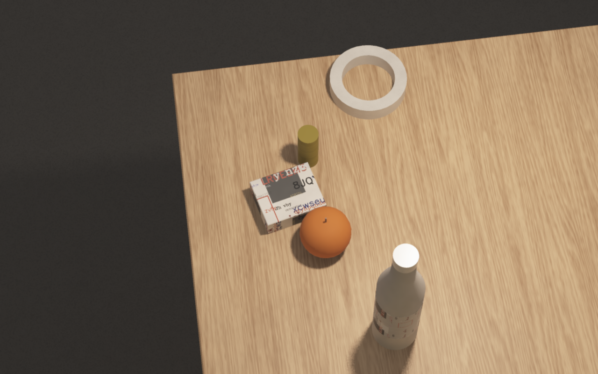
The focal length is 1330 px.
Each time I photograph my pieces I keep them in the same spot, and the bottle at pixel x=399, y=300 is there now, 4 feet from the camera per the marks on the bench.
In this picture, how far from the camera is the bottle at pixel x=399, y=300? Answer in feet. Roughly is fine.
4 feet
